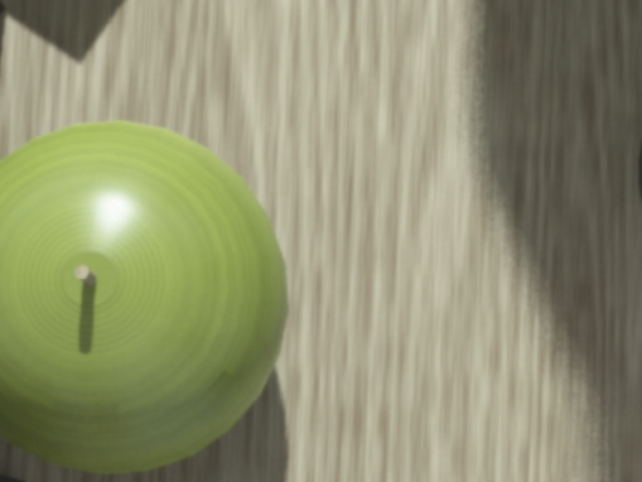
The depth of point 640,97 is 0.495 metres.
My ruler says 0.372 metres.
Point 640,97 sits 0.372 metres from the camera.
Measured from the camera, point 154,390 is 0.326 metres away.
